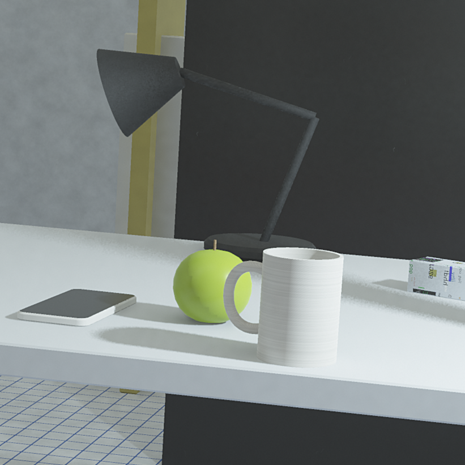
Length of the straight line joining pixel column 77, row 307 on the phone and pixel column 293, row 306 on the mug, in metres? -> 0.27 meters
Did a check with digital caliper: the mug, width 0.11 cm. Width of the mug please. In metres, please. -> I think there's been a mix-up: it looks like 0.11 meters, not 0.11 cm.
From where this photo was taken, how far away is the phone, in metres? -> 1.44 meters
